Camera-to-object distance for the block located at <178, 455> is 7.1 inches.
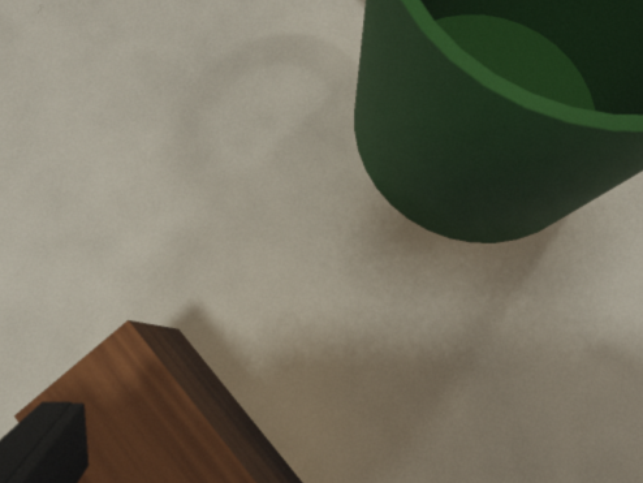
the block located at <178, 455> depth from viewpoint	7.1 inches
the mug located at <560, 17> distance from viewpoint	10 inches
